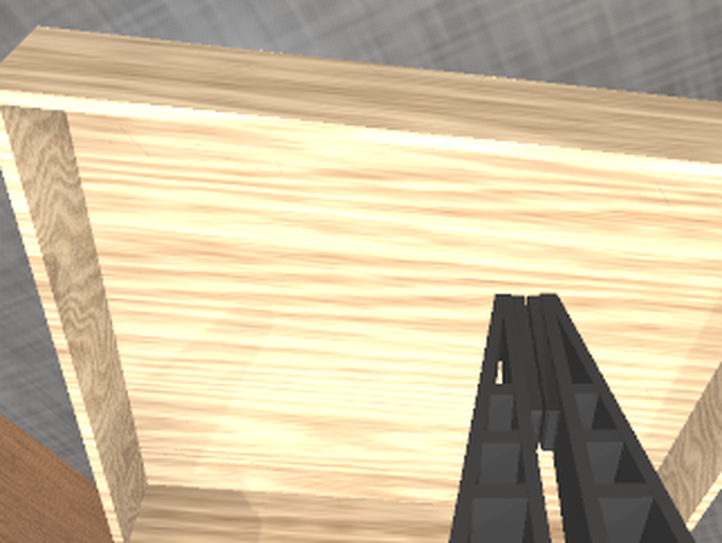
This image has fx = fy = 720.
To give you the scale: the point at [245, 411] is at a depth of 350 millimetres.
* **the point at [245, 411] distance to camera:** 350 millimetres
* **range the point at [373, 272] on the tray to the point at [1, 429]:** 1847 millimetres
